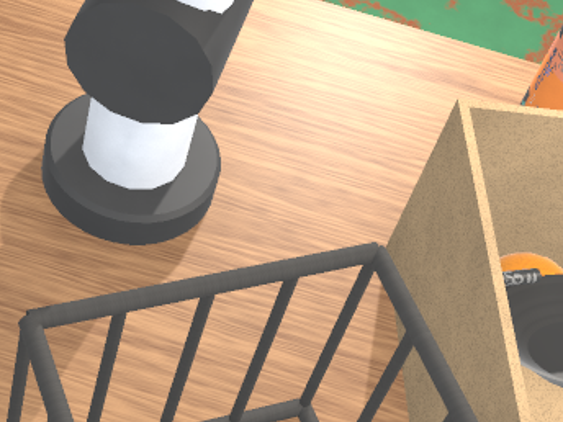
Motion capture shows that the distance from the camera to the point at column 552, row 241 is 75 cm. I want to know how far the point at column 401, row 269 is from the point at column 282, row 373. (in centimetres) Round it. approx. 9 cm
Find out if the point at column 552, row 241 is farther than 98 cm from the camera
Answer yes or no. no
